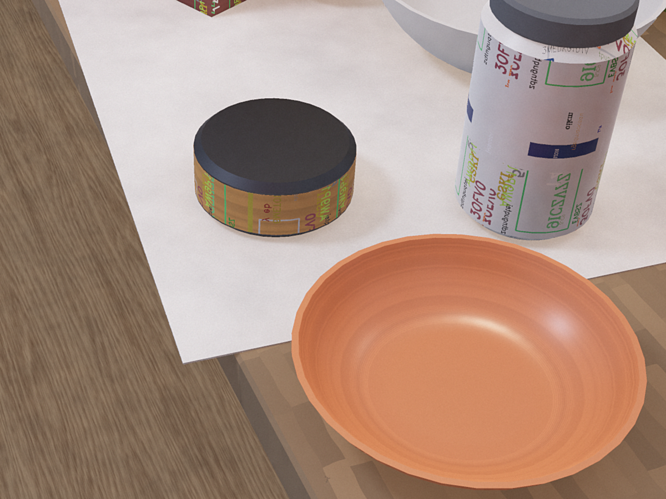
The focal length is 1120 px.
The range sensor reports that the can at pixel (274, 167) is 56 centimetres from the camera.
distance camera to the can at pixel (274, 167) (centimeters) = 56
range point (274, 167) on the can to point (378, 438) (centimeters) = 16.1
